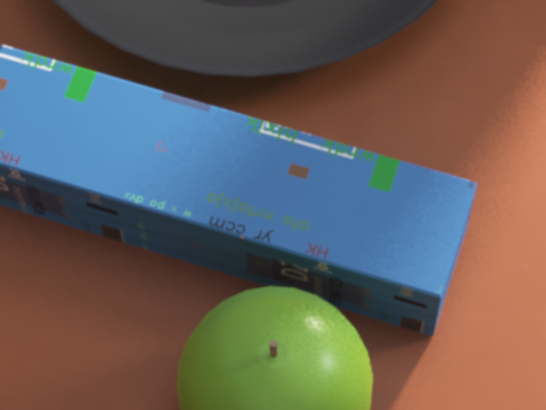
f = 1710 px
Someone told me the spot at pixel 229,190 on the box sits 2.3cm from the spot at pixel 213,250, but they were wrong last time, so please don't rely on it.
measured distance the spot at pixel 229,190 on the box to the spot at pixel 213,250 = 2.6cm
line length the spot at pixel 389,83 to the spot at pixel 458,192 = 8cm
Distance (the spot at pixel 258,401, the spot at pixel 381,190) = 9.7cm
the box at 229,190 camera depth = 61.4cm
